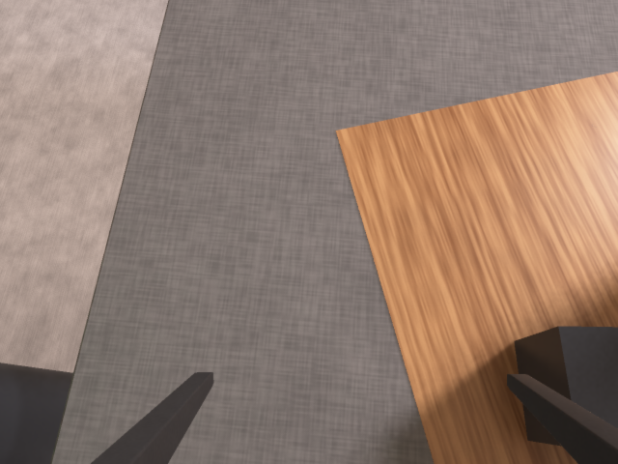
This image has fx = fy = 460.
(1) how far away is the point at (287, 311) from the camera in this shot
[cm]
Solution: The point at (287, 311) sits about 29.3 cm away.
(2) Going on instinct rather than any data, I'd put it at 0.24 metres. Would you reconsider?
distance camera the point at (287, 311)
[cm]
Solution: Looks like 29.3 cm.
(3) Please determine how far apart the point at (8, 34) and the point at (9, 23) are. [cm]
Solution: Straight line: 3.6 cm.
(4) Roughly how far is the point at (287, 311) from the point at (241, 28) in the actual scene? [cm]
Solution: I'd say 23.5 cm.
